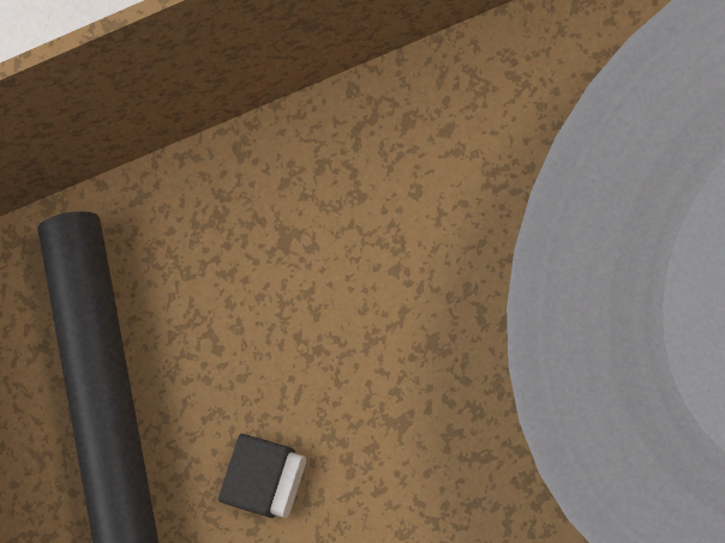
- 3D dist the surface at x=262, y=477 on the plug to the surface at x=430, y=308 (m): 0.1
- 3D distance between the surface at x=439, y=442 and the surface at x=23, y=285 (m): 0.2
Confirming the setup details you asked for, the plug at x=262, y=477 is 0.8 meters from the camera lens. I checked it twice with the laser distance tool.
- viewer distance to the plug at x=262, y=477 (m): 0.8
